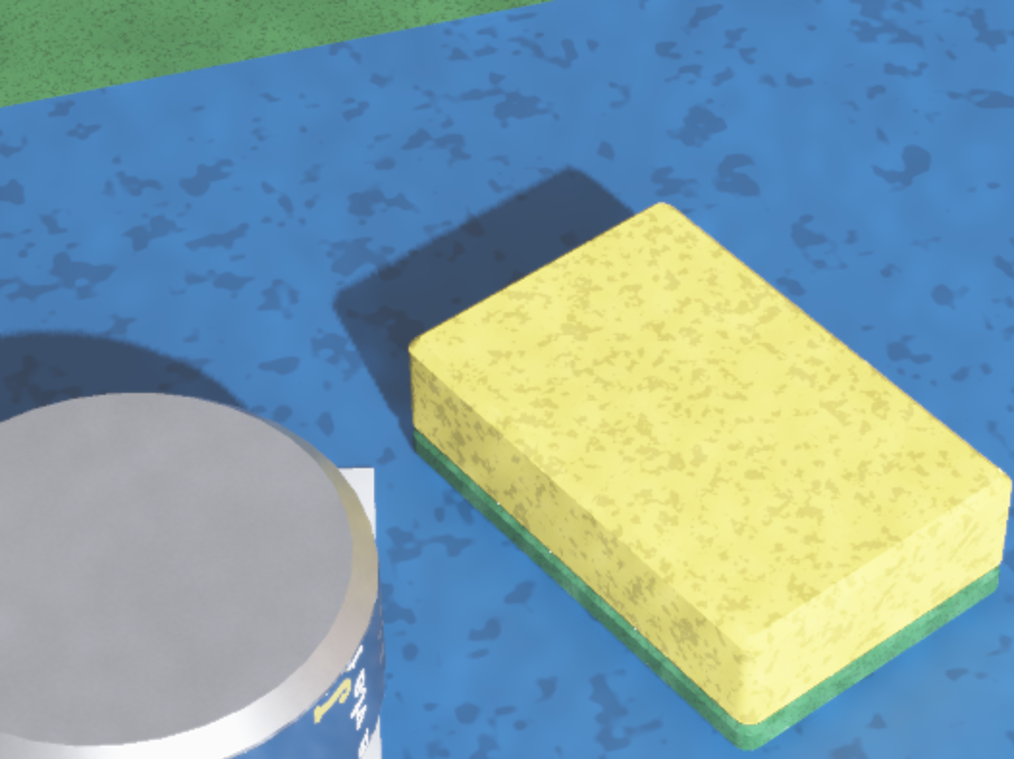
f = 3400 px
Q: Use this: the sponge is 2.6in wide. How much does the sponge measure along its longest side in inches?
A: about 3.8in
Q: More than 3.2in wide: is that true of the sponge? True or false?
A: false
